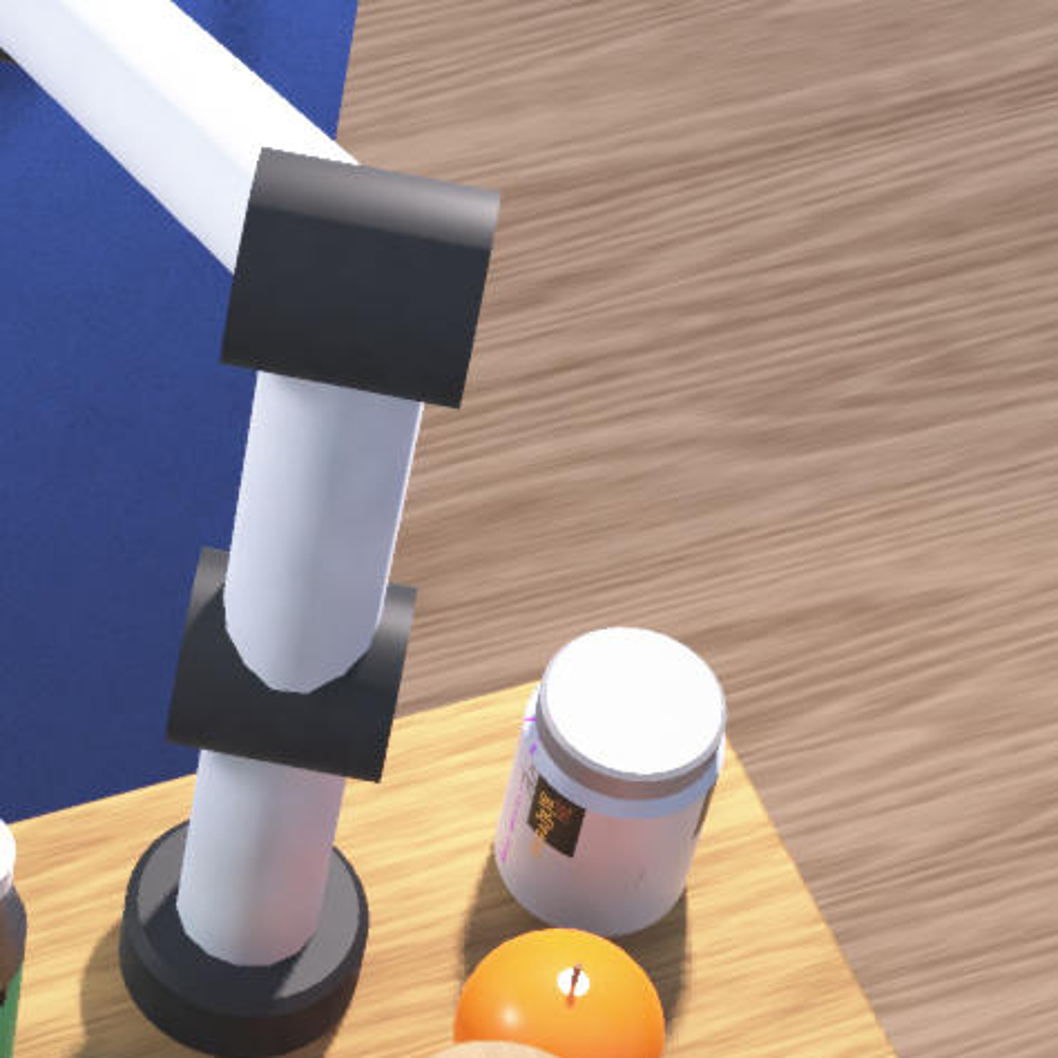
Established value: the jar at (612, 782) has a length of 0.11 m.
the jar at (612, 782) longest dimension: 0.11 m
